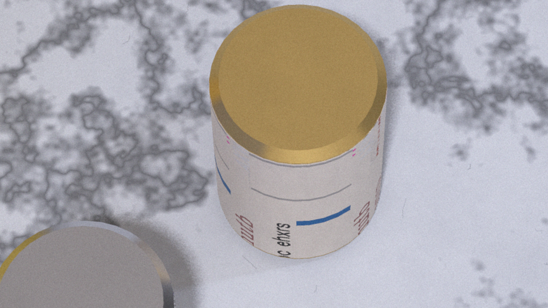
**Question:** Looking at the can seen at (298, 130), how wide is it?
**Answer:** I'd say 72 mm.

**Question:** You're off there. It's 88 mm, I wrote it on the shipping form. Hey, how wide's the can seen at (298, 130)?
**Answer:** It's 88 mm, as stated.

